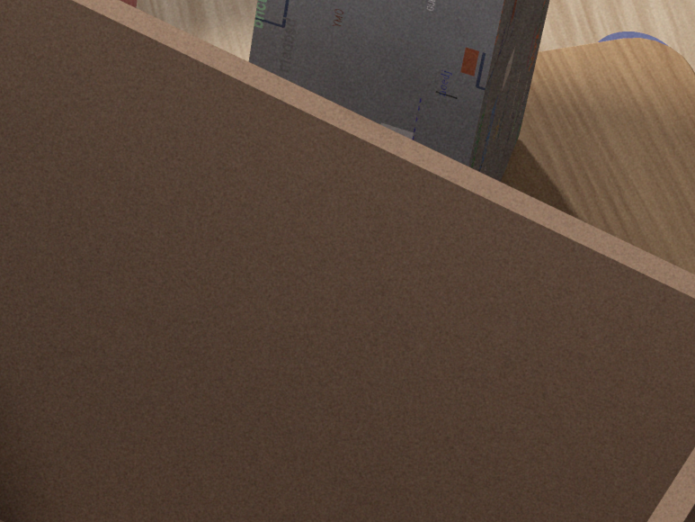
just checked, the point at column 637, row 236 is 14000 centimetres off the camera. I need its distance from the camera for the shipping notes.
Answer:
It looks closer to 106.7 centimetres, so I'd double-check that 14000 centimetres.
